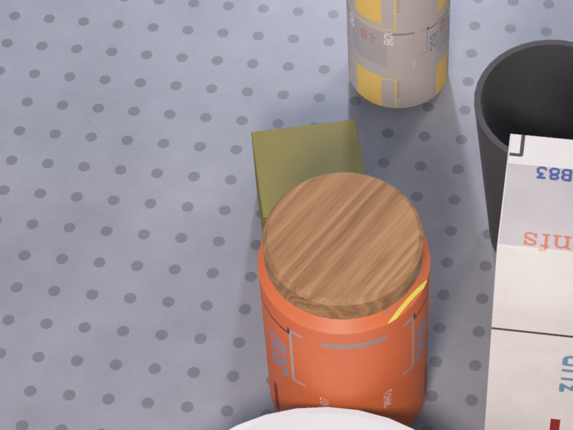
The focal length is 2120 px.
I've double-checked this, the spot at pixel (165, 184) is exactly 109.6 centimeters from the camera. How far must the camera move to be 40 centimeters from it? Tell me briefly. That would be 69.6 centimeters.
